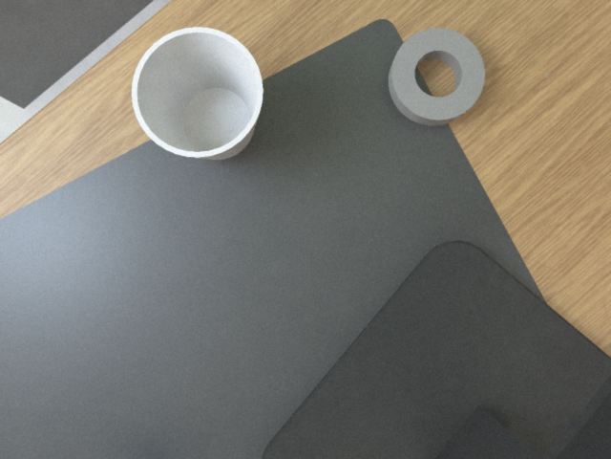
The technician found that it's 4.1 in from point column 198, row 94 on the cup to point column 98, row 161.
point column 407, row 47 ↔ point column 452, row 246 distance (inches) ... 6.7
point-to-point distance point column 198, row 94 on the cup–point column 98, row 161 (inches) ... 4.1
